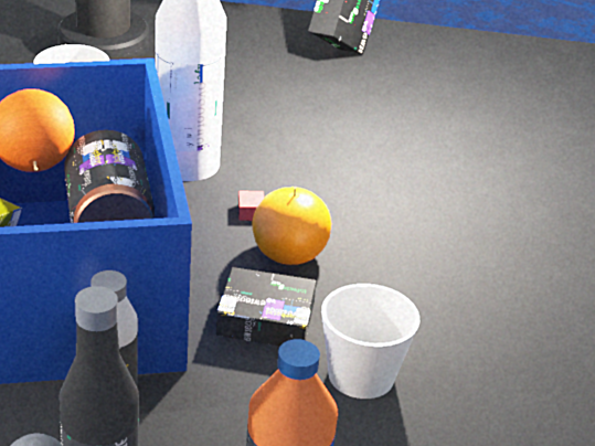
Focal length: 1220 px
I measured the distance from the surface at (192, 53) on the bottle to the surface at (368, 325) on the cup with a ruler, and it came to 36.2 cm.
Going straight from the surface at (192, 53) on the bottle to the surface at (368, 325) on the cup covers 36.2 cm.
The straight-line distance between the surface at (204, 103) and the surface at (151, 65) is 10.2 cm.
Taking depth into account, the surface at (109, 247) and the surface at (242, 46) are 70.1 cm apart.
